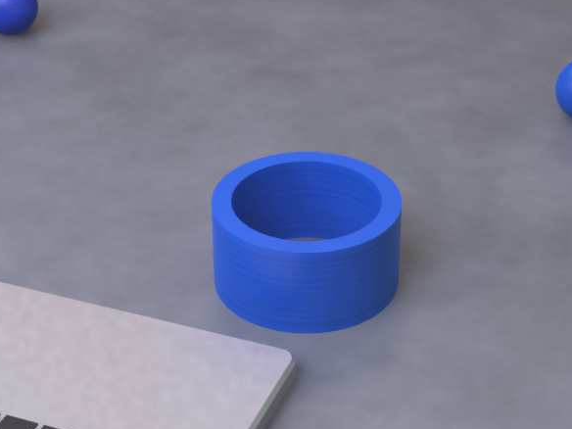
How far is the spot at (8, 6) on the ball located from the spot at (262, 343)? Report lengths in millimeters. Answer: Around 377 millimeters.
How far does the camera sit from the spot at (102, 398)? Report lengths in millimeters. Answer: Around 662 millimeters.
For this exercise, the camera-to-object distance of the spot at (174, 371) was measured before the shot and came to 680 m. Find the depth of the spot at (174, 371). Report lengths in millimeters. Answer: That 680 m doesn't fit this picture. I'd estimate 677 millimeters.
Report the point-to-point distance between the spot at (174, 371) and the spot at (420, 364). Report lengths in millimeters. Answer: Around 118 millimeters.
